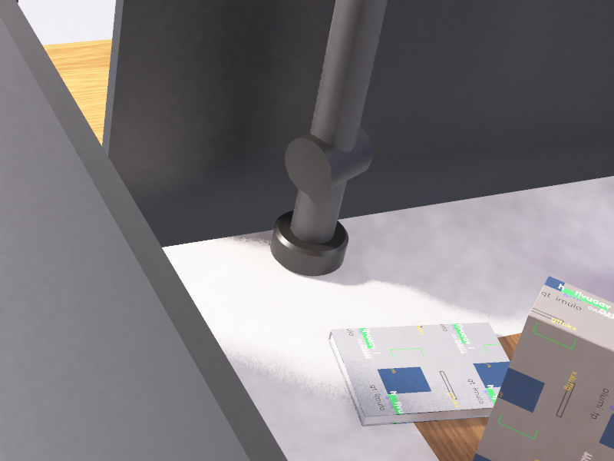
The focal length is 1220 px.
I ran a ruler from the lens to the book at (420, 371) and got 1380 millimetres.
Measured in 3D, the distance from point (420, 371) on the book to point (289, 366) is 148 millimetres.
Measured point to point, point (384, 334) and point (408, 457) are 174 millimetres apart.
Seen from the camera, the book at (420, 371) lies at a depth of 1380 millimetres.
